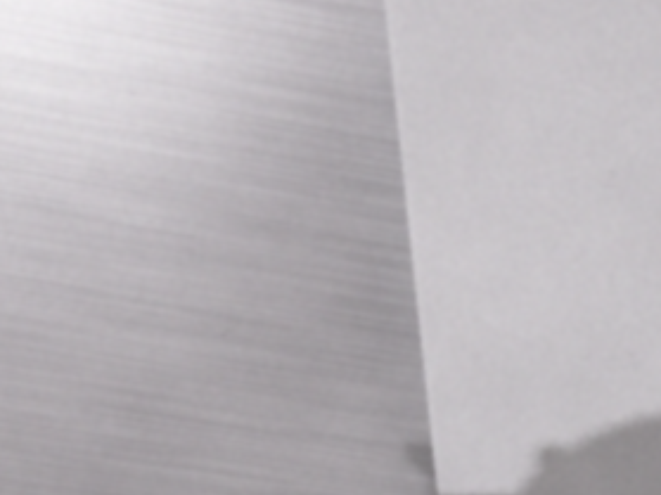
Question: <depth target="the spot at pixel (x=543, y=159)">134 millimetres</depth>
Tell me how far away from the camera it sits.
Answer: 134 millimetres

